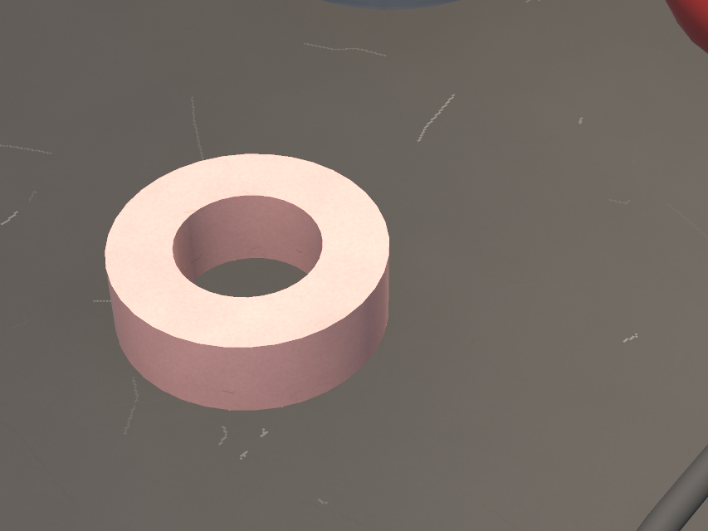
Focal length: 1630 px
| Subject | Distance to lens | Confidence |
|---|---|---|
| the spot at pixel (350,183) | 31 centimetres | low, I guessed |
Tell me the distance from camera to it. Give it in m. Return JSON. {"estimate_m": 0.361}
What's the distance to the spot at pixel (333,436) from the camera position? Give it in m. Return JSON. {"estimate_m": 0.332}
